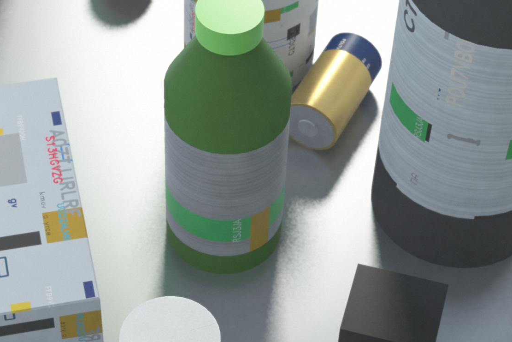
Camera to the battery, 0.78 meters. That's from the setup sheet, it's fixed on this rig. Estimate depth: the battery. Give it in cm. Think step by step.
Depth = 78.0 cm (given)
No estimate is needed, so the answer is 78.0 cm.
